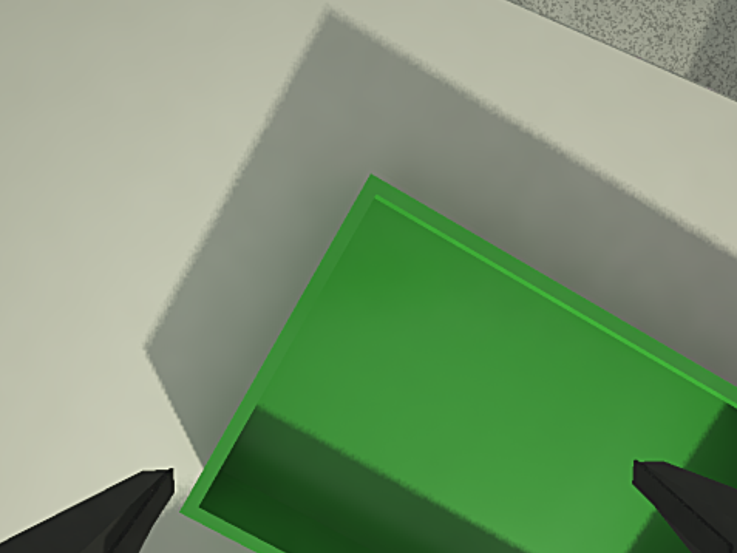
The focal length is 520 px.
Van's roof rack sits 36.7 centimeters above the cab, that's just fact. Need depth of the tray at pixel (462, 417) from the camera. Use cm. It's 27.3 centimeters away.
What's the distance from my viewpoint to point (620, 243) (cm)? Roughly 26.8 centimeters.
